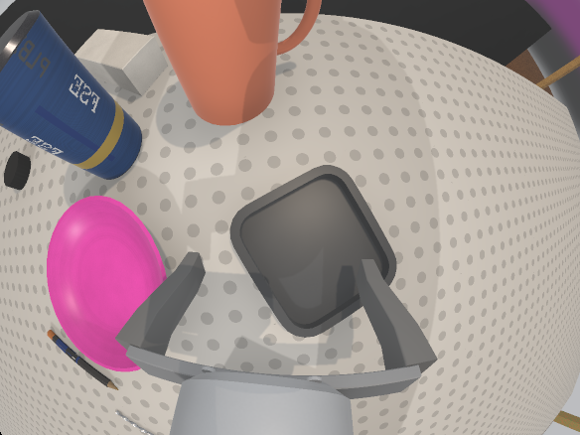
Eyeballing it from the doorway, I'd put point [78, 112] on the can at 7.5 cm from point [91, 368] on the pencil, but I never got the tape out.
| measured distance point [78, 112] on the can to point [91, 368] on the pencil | 20.2 cm |
